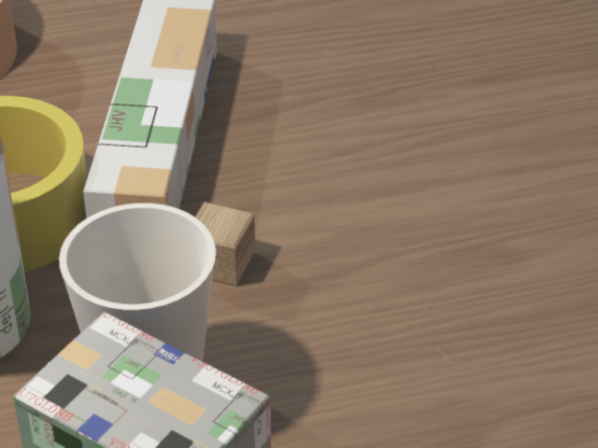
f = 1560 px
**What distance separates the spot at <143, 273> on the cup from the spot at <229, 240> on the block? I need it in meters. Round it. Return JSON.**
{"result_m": 0.06}

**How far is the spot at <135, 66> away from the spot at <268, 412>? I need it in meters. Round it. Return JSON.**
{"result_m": 0.31}

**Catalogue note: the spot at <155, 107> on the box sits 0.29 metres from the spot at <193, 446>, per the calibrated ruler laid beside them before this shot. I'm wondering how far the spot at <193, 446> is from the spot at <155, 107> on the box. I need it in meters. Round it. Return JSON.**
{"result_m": 0.29}

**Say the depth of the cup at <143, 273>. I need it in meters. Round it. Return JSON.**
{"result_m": 0.74}

